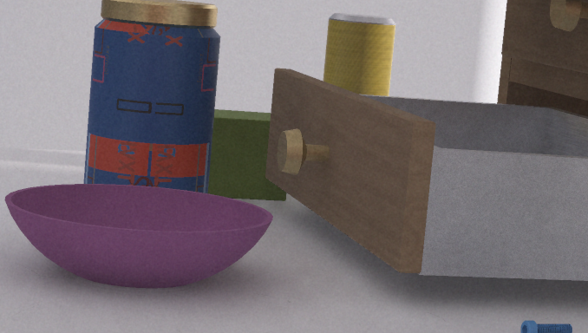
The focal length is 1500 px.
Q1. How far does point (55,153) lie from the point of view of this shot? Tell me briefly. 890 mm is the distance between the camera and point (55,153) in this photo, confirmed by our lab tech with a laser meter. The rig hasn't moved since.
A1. The depth is 890 mm.

